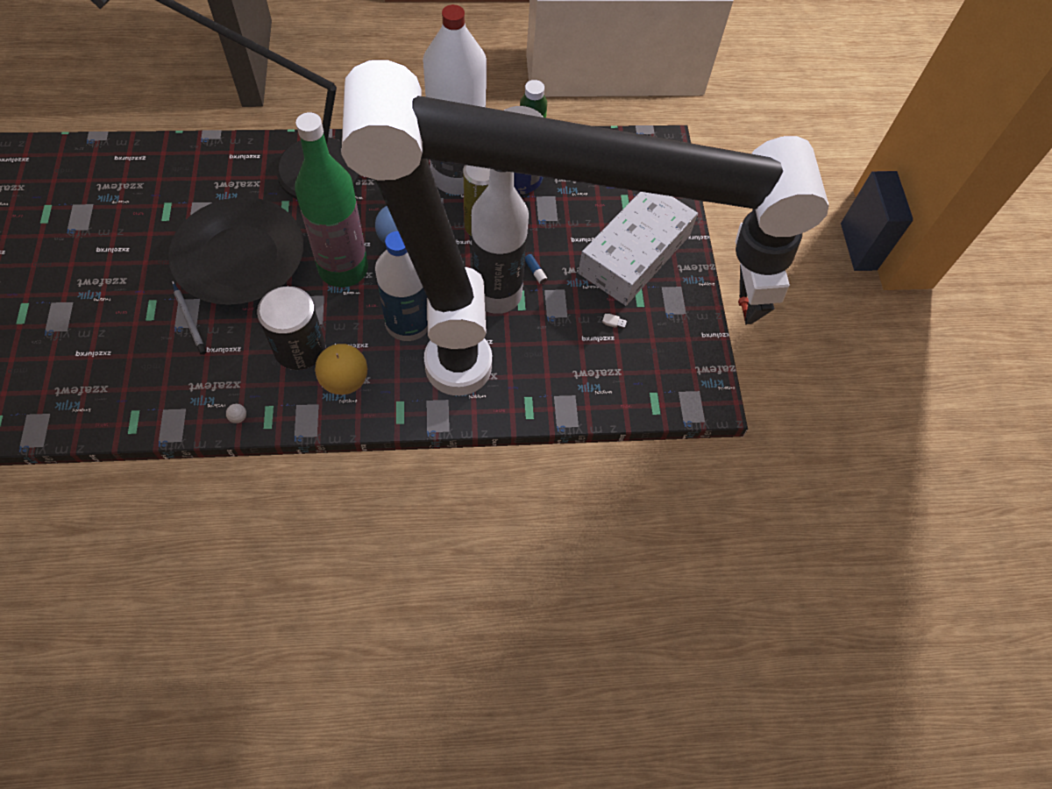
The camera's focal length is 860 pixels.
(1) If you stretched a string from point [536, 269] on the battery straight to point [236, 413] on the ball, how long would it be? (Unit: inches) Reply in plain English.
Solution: Straight-line distance, point [536, 269] on the battery to point [236, 413] on the ball: 19.1 in.
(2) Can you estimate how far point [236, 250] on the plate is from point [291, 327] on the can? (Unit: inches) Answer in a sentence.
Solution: Between point [291, 327] on the can and point [236, 250] on the plate, the distance is 10.2 in.
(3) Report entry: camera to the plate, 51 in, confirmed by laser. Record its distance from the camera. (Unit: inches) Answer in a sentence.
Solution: The range from the camera to the plate is 51 in.
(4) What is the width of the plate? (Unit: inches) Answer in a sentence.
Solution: Width-wise, the plate comes in at 7.7 in.
